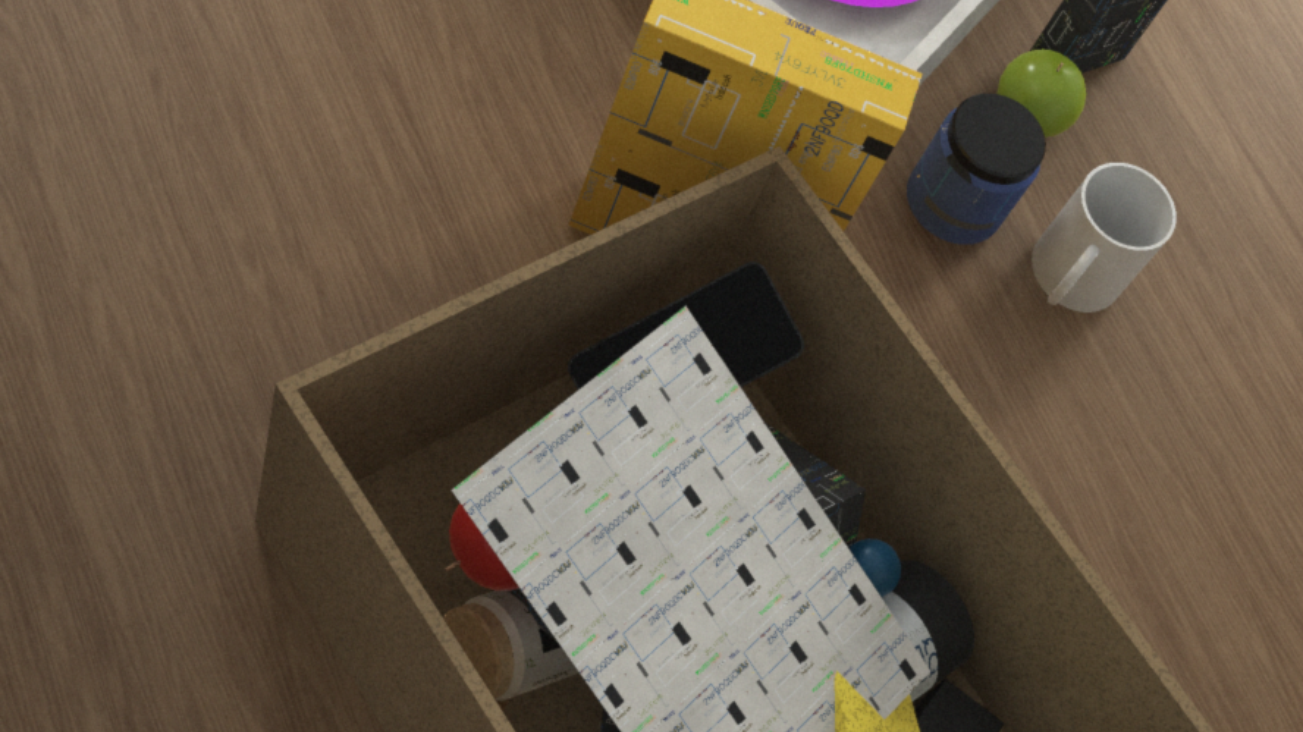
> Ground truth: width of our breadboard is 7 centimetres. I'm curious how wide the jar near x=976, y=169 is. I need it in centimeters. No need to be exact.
about 8 centimetres
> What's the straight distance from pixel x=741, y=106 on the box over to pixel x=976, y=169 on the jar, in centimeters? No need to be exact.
about 27 centimetres
